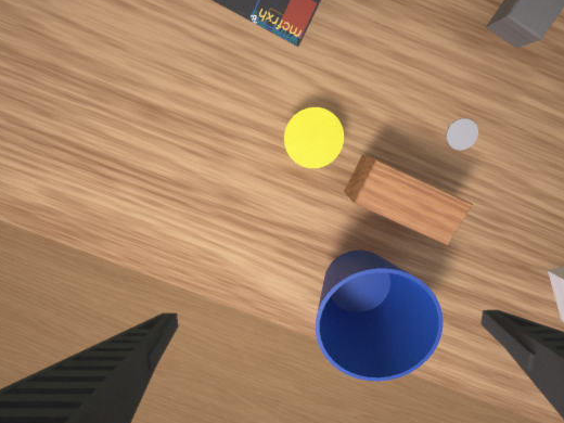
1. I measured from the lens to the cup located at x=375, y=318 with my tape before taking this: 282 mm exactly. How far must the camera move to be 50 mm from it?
232 mm
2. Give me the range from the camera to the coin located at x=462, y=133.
263 mm
